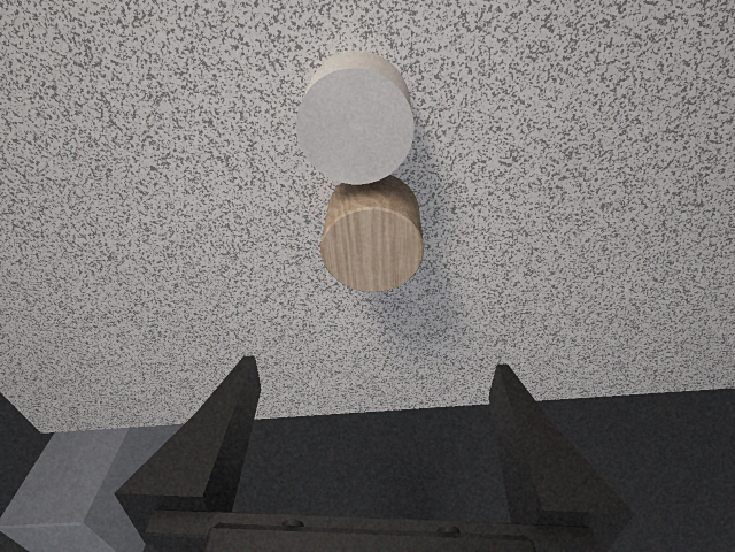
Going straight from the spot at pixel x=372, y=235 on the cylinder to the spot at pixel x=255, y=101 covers 69 millimeters.
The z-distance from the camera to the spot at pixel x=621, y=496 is 2086 millimeters.
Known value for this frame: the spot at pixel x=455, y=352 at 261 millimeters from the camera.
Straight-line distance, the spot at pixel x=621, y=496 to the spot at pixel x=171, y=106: 2513 millimeters.
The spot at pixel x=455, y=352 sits 261 millimeters from the camera.
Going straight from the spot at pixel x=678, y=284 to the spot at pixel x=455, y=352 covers 116 millimeters.
